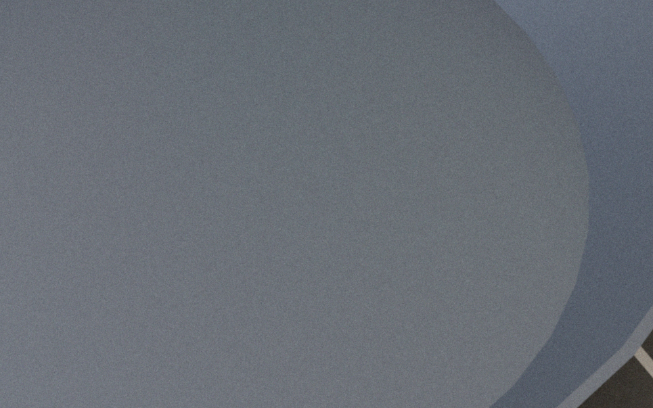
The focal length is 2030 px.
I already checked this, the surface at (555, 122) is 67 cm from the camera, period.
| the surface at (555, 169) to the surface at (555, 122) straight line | 2 cm. |
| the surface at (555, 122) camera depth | 67 cm. |
